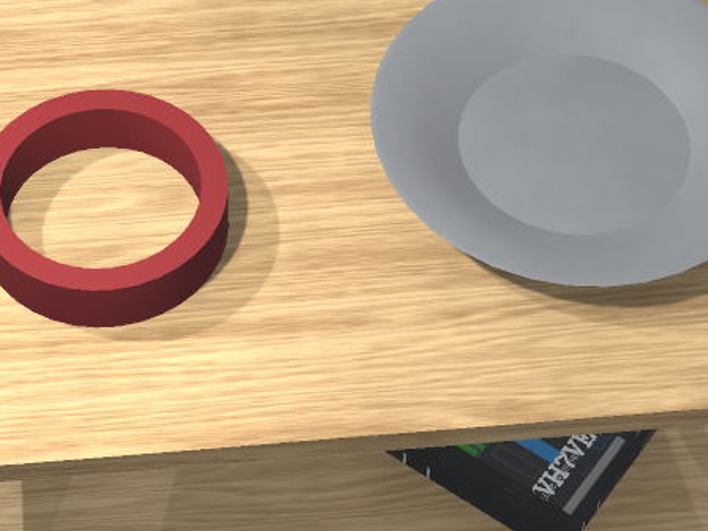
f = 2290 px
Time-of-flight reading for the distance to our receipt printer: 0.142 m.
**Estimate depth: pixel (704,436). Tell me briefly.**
Approximately 1.023 m.

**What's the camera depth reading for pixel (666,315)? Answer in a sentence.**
I'd estimate 0.863 m.

